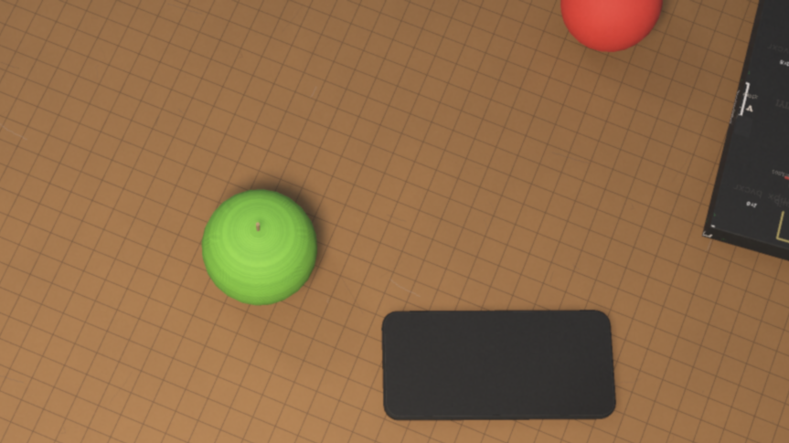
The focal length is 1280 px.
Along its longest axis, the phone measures 15.8 cm.
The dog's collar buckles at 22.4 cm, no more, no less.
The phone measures 7.6 cm across.
